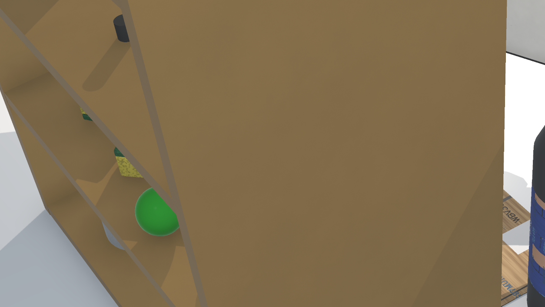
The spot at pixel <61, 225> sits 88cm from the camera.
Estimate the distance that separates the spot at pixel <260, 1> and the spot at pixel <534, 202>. 29.8cm
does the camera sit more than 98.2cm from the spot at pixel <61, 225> no
